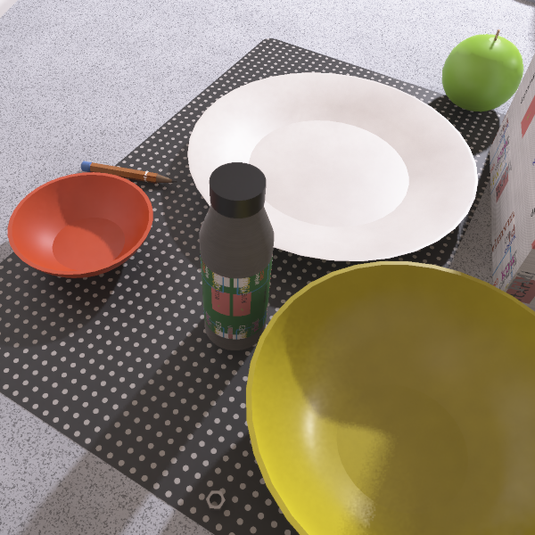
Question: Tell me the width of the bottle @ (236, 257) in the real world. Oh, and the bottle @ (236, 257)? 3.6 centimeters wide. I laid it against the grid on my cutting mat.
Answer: 3.6 centimeters.

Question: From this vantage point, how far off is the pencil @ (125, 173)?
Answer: 41.6 centimeters.

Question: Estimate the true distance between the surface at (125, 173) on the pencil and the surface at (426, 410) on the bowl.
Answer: 27.4 centimeters.

